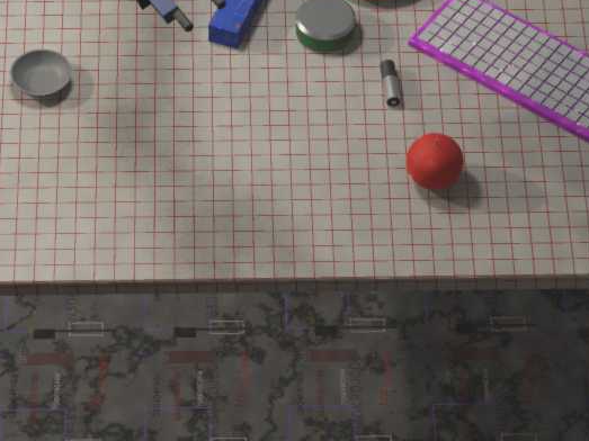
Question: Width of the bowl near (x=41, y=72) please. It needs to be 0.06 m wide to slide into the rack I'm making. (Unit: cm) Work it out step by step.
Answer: Depth ≈ 394.6 cm
Edge pixels: (10, 72), (71, 72)
Size in the image = 71 − 10 = 61 px
Focal length ≈ 2820 px
Real size = depth × size in the image ÷ focal length = 394.6 × 61 ÷ 2820 = 8.5 cm
